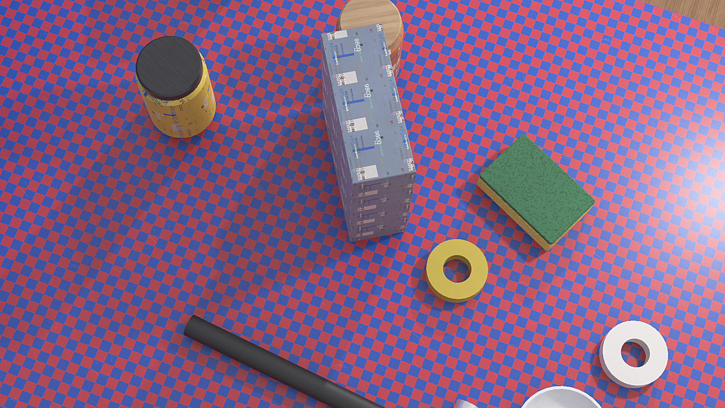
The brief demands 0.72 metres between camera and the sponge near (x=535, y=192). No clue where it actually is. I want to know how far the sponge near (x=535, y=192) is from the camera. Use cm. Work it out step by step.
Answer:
Physical size ≈ 11.5 cm
Endpoints: (498, 156), (571, 227)
Size in the image = √((571 - 498)² + (227 - 156)²) = 102 px
Focal length ≈ 1210 px
Depth = focal length · physical size / size in the image = 1210 · 11.5 / 102 = 136.4 cm
